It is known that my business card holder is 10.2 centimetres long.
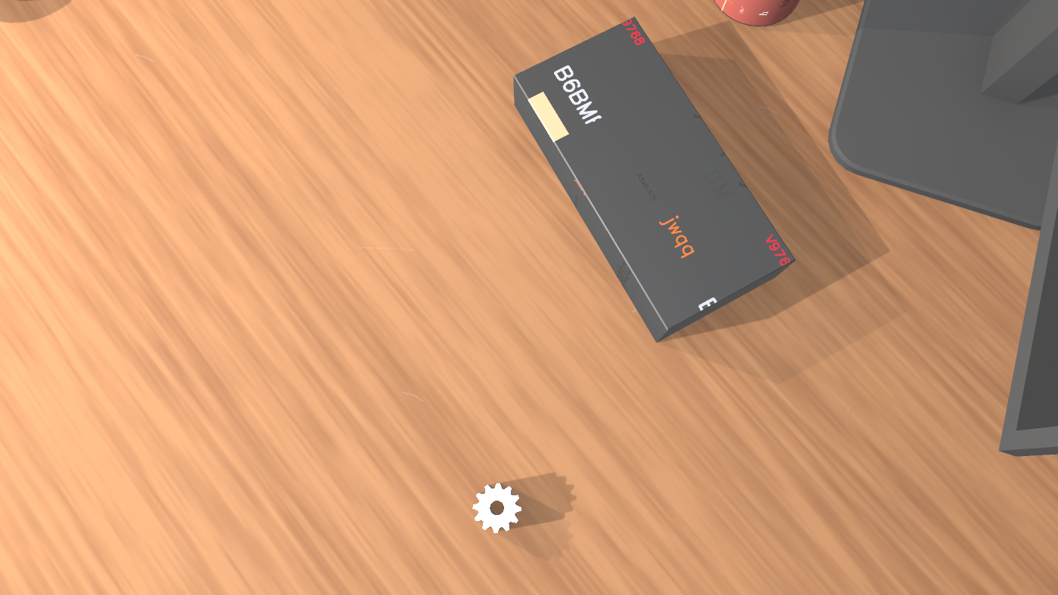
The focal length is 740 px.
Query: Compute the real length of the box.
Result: 19.4 centimetres
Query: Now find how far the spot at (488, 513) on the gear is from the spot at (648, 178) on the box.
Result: 22.6 centimetres
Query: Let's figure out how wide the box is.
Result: 9.8 centimetres
